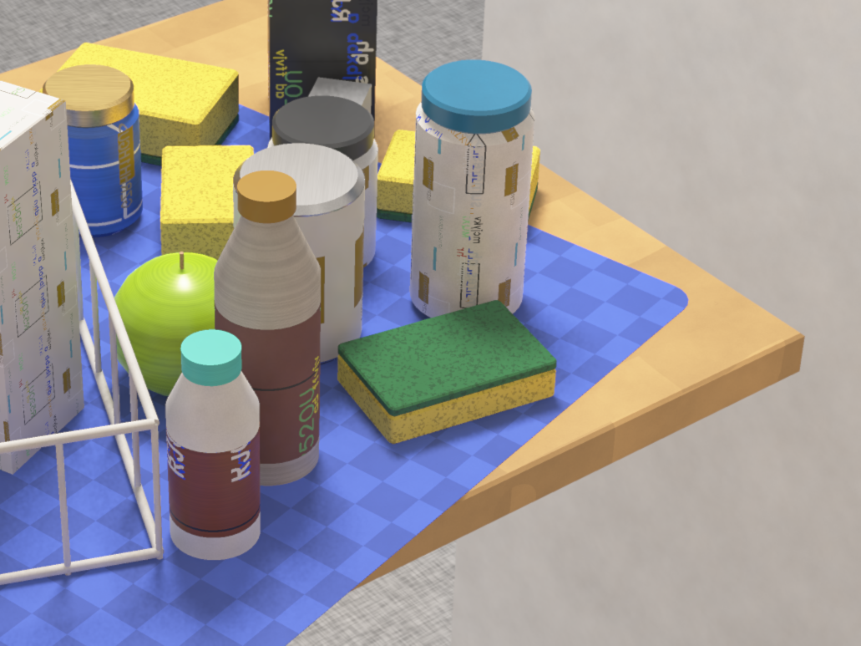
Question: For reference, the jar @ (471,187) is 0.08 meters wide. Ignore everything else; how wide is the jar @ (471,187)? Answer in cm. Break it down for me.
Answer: Physical span ≈ 8.0 cm (given)
Answer: 8.0 cm
